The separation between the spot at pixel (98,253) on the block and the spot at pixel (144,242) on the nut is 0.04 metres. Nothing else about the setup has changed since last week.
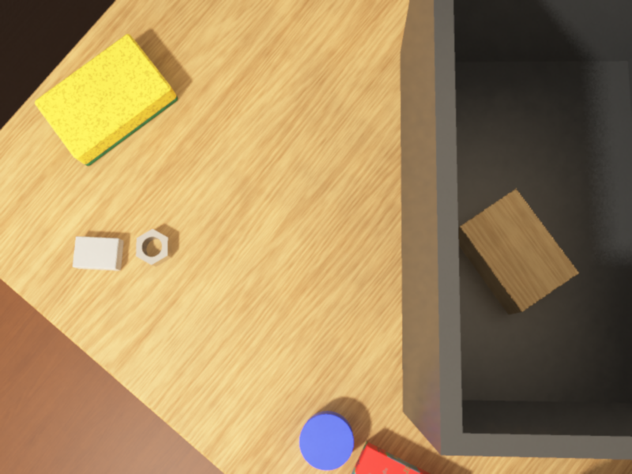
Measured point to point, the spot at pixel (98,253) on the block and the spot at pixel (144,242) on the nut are 0.04 metres apart.
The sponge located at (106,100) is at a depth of 0.58 metres.
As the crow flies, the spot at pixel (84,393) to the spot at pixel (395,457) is 0.88 metres.
